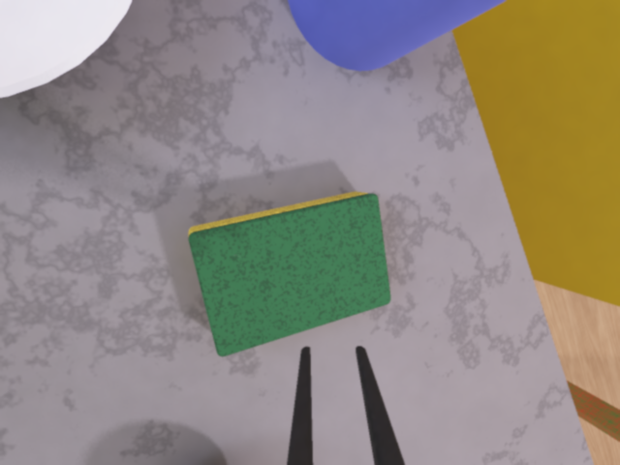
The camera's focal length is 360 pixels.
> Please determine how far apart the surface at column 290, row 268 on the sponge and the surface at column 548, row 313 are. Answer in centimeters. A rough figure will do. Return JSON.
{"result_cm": 166}
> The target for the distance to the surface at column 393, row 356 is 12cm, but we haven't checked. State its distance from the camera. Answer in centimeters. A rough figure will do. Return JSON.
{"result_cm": 23}
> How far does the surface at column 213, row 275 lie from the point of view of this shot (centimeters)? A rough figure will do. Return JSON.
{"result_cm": 17}
